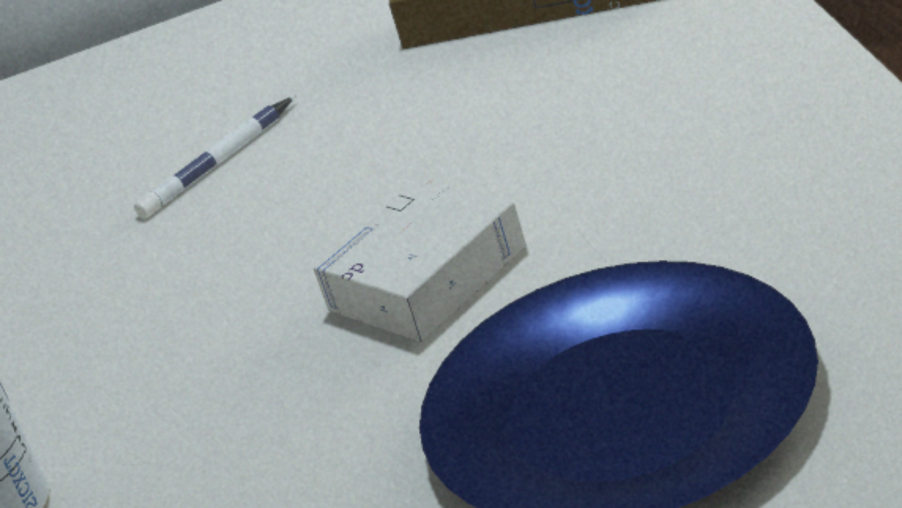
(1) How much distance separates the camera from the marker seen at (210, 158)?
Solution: Its depth is about 139.7 centimeters.
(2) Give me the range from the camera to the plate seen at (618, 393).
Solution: It's about 109.6 centimeters away.
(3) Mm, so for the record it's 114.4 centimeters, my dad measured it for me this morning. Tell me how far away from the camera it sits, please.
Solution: You said it's 114.4 centimeters.
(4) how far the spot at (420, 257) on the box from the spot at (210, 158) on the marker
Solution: I get 26.8 centimeters.
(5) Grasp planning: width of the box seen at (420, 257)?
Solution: 11.4 centimeters
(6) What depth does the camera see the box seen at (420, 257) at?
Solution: It's 124.7 centimeters away.
